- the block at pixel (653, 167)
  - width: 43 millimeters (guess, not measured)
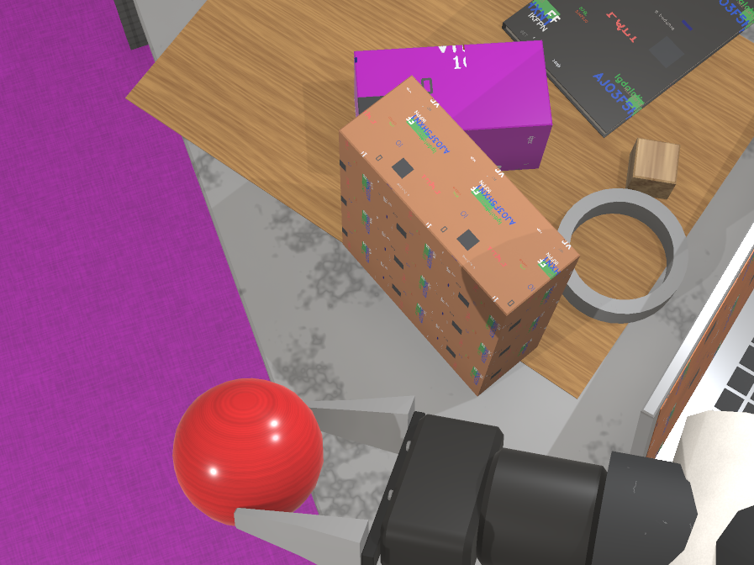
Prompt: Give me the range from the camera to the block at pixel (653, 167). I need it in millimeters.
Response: about 970 millimeters

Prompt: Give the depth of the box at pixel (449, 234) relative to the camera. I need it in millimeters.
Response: about 774 millimeters

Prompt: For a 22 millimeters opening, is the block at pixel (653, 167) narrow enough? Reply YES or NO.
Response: NO

